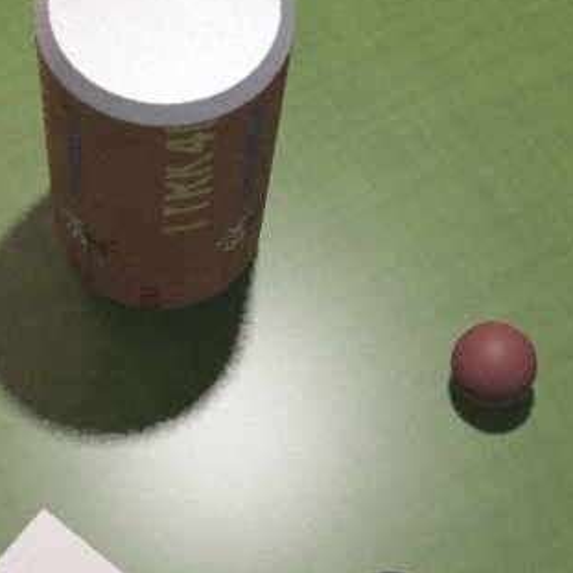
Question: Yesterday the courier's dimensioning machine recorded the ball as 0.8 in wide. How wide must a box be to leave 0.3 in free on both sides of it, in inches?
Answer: That comes to 1.4 in.

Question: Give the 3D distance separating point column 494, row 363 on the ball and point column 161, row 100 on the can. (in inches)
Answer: 4.7 in

